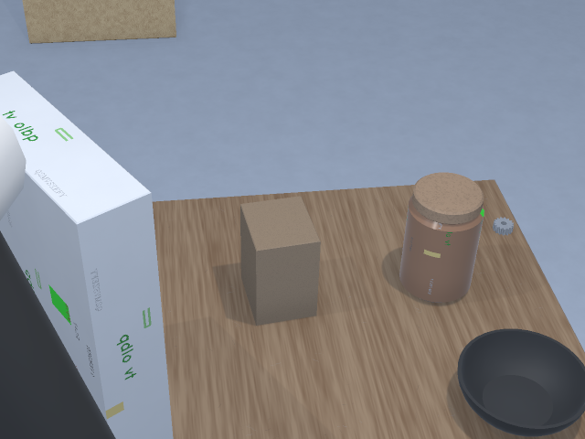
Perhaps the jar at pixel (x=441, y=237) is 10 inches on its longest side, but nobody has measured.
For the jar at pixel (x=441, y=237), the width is 2.9 inches.
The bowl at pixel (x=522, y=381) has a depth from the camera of 34.1 inches.
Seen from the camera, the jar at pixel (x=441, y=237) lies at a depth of 35.1 inches.
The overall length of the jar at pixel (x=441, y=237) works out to 5.1 inches.
